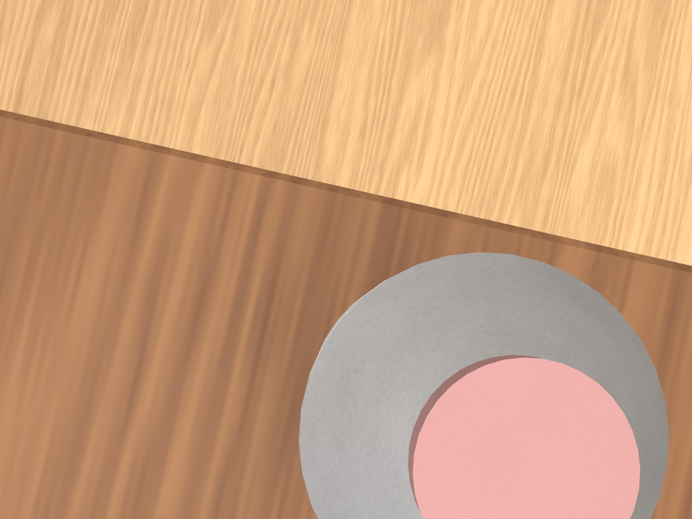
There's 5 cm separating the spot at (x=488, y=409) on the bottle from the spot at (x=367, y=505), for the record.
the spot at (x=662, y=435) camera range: 28 cm
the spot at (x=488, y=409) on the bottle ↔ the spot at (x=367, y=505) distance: 5 cm
